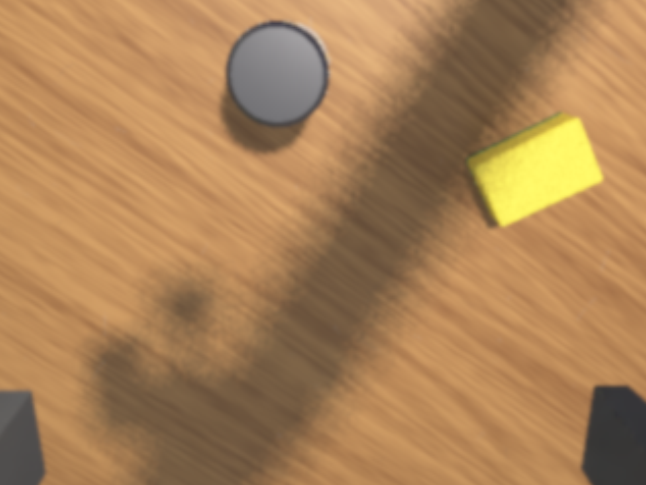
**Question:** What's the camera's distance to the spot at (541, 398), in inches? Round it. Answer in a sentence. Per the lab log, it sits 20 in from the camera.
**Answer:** The stated value is 20 in.

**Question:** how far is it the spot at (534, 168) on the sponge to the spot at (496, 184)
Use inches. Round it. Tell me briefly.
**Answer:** Straight line: 1 in.

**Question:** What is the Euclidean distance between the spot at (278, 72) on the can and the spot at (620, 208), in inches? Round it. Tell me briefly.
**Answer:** 11 in

